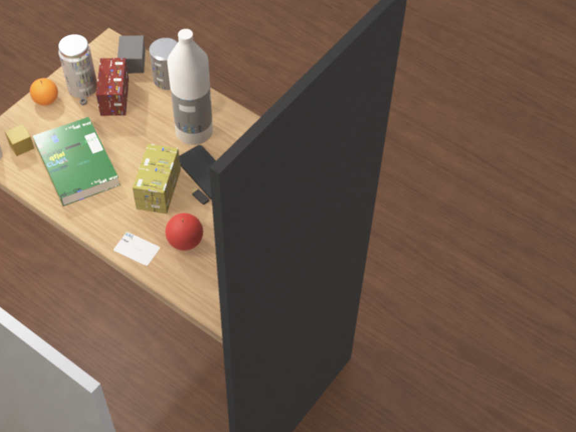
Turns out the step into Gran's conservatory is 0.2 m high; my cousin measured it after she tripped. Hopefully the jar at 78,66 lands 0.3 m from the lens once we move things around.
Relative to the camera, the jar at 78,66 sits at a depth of 2.2 m.
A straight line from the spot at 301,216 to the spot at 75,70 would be 0.7 m long.
